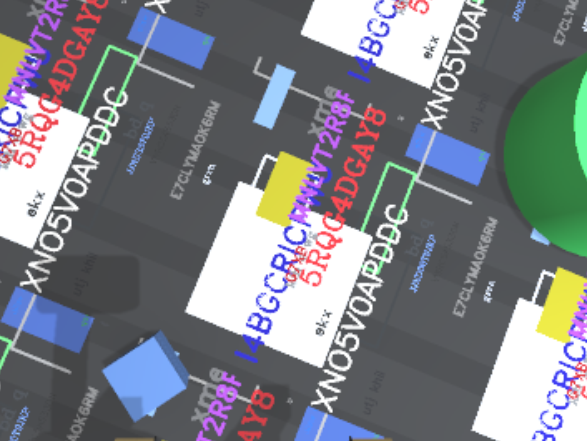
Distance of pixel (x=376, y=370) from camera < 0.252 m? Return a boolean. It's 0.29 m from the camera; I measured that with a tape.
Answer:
false
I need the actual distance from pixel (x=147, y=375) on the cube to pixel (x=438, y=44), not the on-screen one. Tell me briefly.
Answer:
The vector from pixel (x=147, y=375) on the cube to pixel (x=438, y=44) has a length of 0.285 m.
